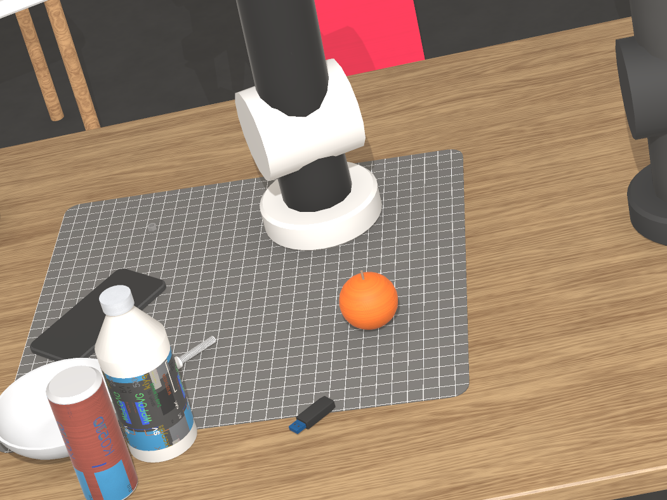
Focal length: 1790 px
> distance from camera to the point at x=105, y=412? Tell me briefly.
I'd say 1.63 m.
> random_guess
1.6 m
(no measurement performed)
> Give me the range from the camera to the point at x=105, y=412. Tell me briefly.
Looks like 1.63 m.
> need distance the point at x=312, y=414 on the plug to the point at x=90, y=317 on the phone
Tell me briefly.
Around 0.33 m.
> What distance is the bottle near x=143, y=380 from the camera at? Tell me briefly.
About 1.66 m from the camera.
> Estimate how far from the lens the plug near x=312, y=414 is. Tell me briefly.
It's roughly 1.71 m from the lens.
